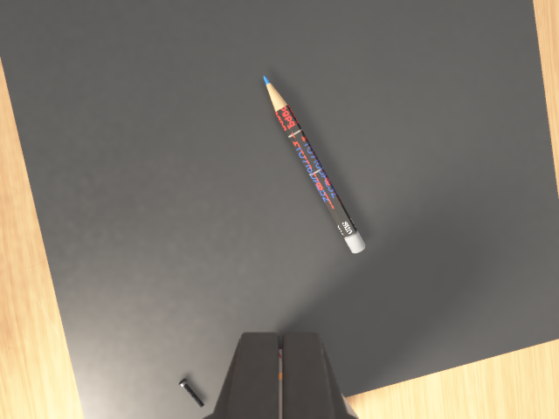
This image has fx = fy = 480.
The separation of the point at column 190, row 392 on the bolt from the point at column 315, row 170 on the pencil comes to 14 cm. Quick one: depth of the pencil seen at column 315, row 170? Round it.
Roughly 26 cm.
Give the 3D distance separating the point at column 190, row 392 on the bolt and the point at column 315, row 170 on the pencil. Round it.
14 cm.
